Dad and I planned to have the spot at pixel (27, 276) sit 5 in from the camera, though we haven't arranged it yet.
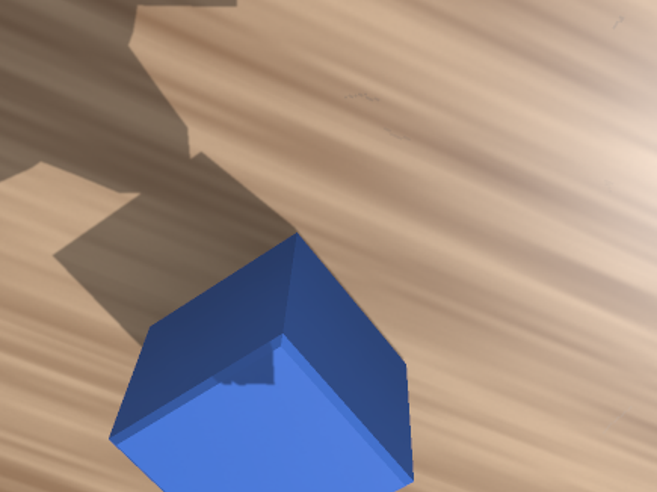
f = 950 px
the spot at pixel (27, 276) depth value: 6 in.
